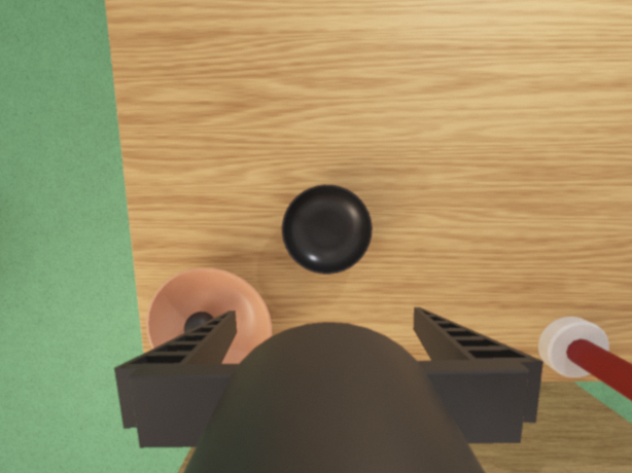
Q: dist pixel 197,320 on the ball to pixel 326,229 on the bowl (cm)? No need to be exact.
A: It's about 23 cm.
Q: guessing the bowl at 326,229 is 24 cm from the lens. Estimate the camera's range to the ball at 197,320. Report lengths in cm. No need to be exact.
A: That's 38 cm.
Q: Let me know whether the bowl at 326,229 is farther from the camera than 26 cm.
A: yes
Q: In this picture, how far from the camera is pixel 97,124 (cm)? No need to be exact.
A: I'd say 105 cm.
